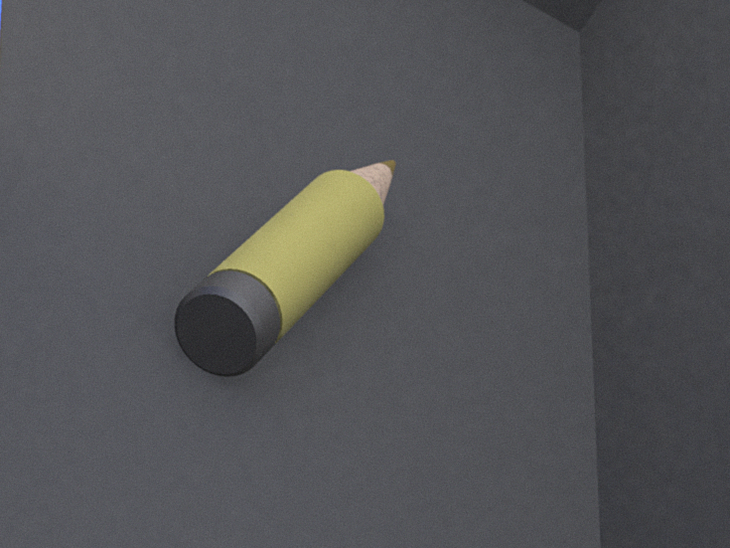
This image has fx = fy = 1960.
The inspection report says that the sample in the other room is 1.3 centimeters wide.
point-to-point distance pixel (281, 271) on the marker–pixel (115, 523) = 6.1 centimeters
